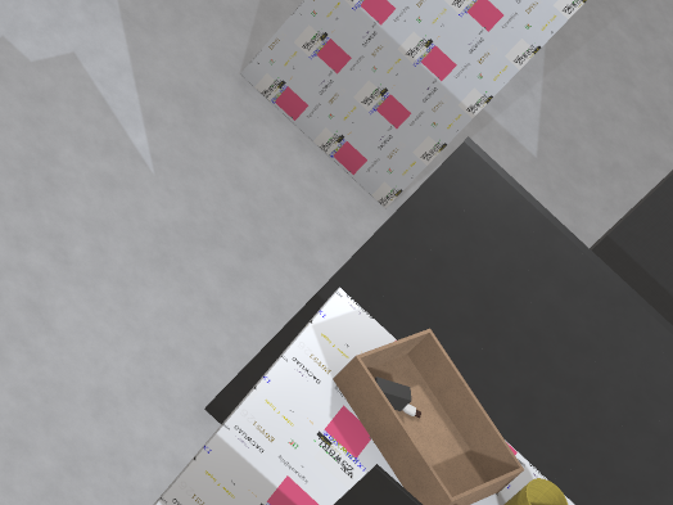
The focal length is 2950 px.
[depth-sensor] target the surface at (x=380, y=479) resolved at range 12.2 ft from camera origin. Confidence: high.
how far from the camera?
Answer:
12.2 ft
